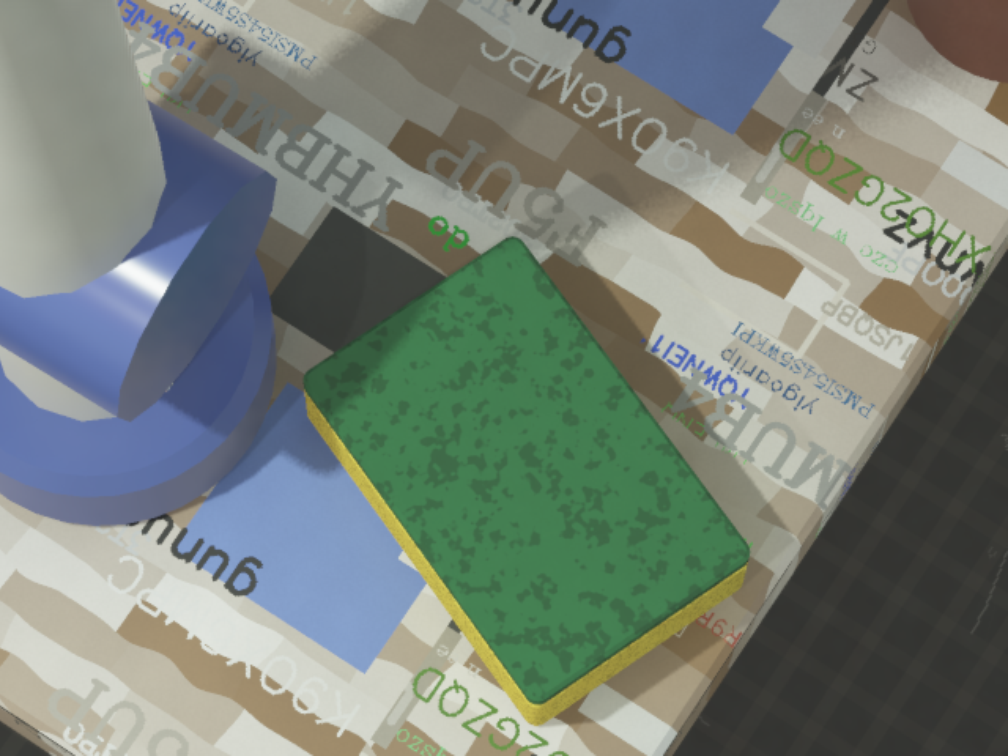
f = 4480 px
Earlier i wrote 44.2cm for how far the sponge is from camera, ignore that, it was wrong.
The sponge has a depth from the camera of 104.5cm.
